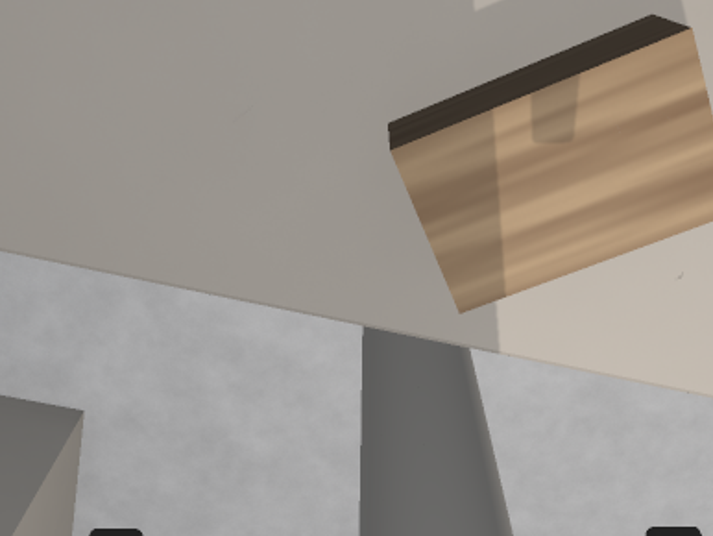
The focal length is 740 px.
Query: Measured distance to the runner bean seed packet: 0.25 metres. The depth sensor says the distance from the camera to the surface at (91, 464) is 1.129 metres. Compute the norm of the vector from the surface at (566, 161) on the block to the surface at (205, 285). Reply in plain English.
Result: It comes to 0.084 metres.
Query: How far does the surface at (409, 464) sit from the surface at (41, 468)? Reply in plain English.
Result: Straight line: 0.714 metres.
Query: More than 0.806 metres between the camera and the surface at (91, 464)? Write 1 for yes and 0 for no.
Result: 1
